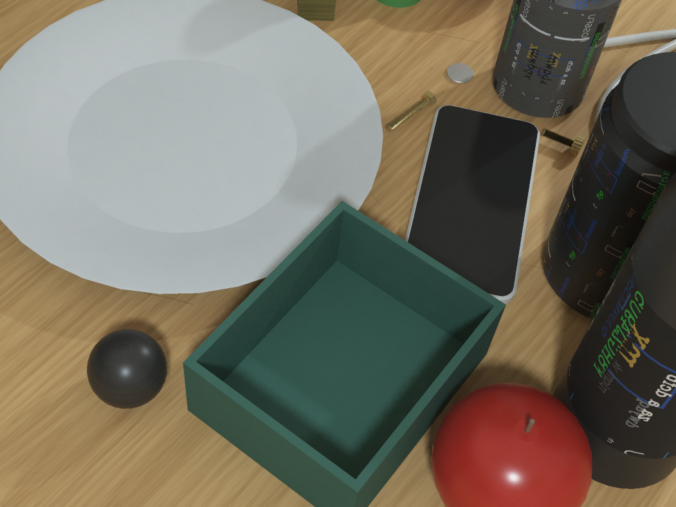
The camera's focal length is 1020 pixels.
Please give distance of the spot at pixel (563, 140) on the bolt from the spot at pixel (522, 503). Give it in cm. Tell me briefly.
They're about 28.7 centimeters apart.
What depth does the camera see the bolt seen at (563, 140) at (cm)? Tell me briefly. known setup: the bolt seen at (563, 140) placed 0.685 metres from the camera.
That's given as 68.5 centimeters.
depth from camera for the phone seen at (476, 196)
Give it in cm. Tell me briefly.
65.3 centimeters from the camera.
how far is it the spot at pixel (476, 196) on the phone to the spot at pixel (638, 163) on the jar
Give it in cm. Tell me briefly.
I get 15.6 centimeters.
